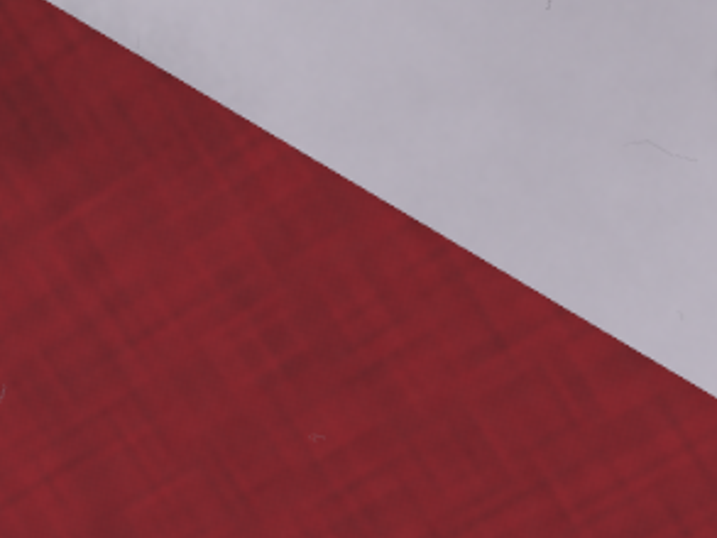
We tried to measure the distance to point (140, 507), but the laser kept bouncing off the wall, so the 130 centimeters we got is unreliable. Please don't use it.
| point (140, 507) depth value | 14.8 centimeters |
